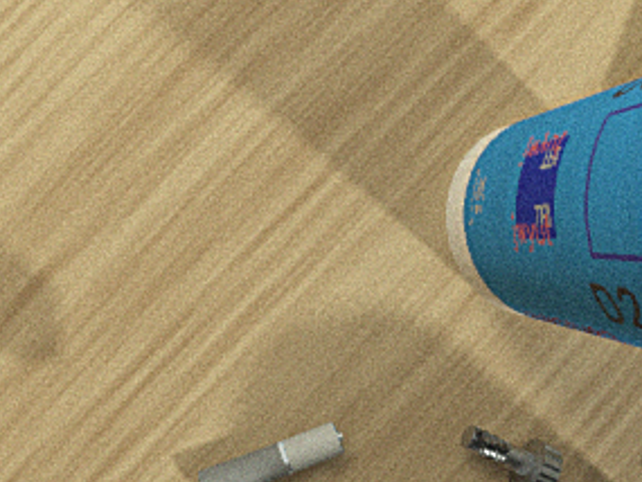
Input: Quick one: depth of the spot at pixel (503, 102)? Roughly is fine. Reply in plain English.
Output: The camera is 21 cm from the spot at pixel (503, 102).
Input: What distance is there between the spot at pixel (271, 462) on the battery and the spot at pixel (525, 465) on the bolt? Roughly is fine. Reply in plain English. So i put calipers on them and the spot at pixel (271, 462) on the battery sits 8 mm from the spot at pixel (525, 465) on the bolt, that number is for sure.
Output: 8 mm can't be right. It looks like about 8 cm.
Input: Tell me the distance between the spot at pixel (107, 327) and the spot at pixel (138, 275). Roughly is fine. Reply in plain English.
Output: I get 2 cm.
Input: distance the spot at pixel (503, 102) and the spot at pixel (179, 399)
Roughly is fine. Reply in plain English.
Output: Roughly 14 cm in a straight line.
